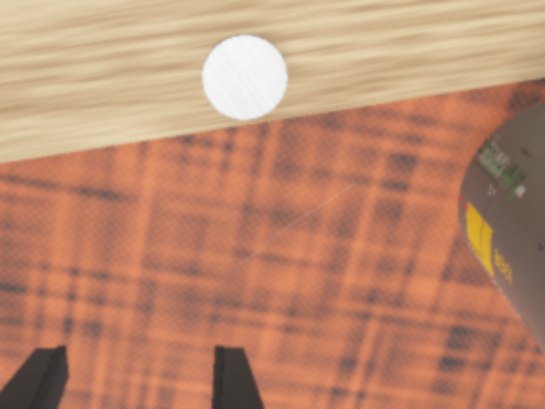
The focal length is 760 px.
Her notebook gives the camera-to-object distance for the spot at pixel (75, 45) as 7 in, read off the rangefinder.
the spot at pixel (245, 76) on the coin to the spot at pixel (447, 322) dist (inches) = 3.6
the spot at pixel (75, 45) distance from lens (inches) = 7
